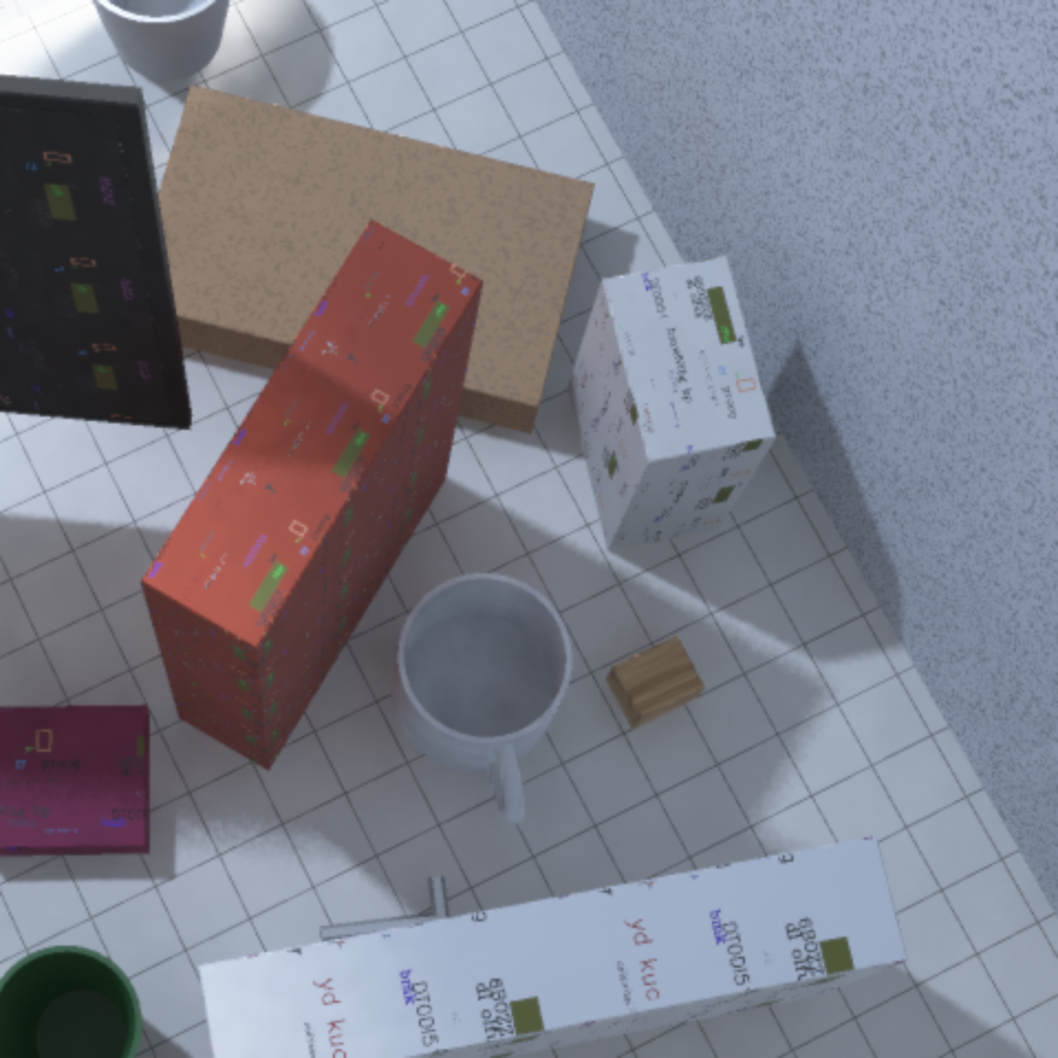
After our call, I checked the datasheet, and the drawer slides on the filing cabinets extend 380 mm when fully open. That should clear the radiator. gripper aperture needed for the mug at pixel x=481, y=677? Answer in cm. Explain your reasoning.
Depth ≈ 125.2 cm
Edge pixels: (398, 663), (553, 715)
Size in the image = √((553 − 398)² + (715 − 663)²) = 163 px
Focal length ≈ 2350 px
Real size = depth × size in the image / focal length = 125.2 × 163 / 2350 = 8.7 cm
